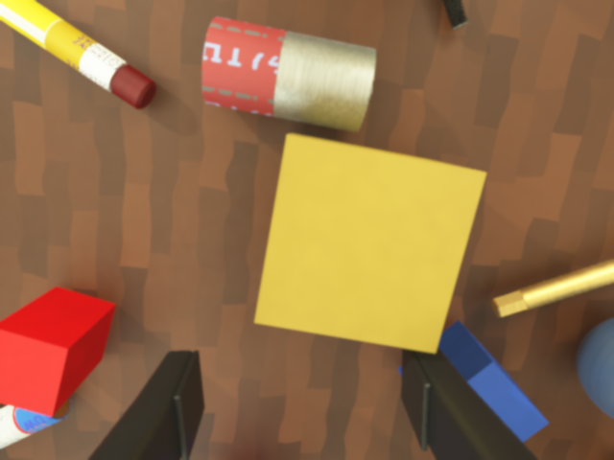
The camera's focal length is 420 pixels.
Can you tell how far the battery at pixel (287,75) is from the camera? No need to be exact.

12 cm.

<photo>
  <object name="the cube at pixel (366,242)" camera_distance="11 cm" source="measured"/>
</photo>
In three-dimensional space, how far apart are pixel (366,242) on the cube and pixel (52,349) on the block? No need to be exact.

10 cm.

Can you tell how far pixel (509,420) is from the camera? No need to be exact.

14 cm.

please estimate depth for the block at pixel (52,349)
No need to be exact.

13 cm.

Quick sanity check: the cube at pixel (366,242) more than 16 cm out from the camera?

No.

